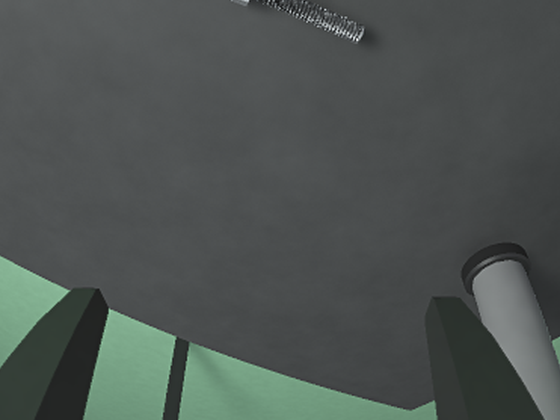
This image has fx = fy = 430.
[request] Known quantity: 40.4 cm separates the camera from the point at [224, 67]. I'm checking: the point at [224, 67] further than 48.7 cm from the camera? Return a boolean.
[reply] False
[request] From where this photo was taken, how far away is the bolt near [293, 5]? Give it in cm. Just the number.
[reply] 34
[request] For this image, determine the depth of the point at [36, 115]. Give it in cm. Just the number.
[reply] 44.1
